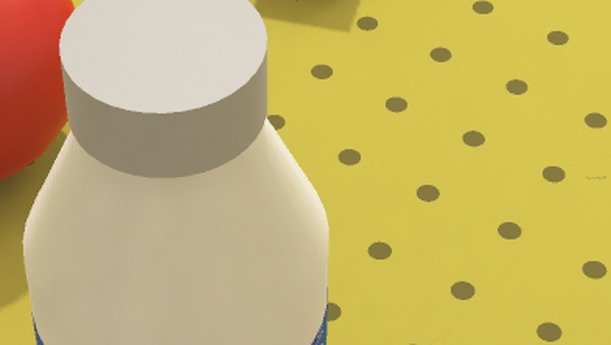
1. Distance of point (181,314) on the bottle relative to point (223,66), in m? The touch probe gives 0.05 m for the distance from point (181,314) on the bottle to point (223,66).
0.05 m
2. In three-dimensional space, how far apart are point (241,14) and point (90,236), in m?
roughly 0.05 m
